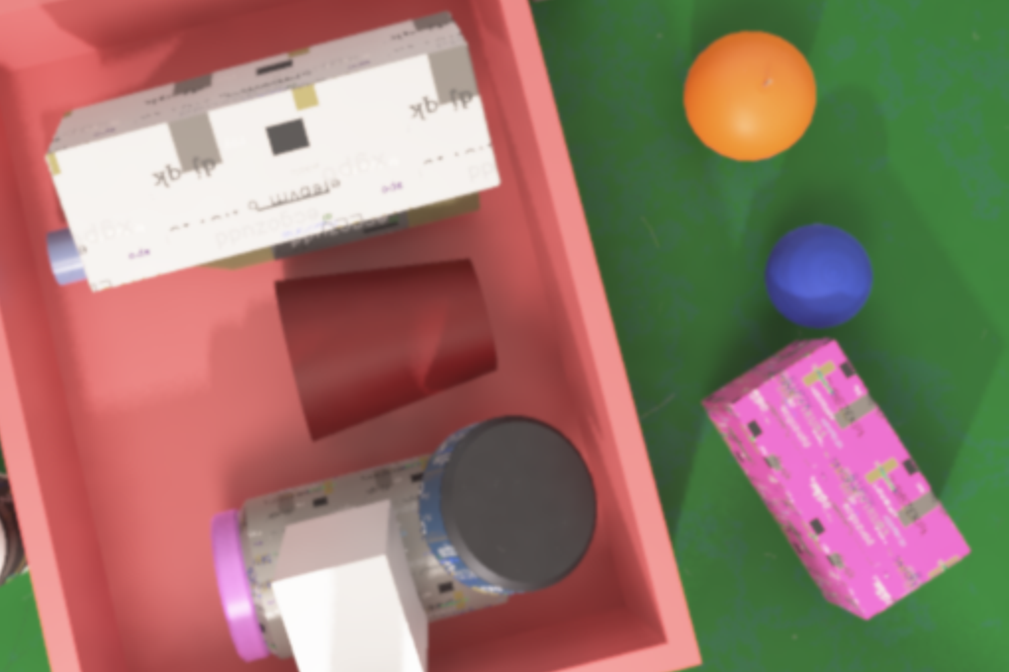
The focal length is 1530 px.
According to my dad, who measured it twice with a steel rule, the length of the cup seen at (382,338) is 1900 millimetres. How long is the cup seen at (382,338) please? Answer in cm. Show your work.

1900 millimetres can't be right, so I'll go by the picture.
Depth ≈ 77.9 cm
Edge pixels: (292, 362), (487, 313)
Apparent size = √((487 − 292)² + (362 − 313)²) = 201 px
Actual size = depth × apparent size / focal length = 77.9 × 201 / 1530 = 10.2 cm
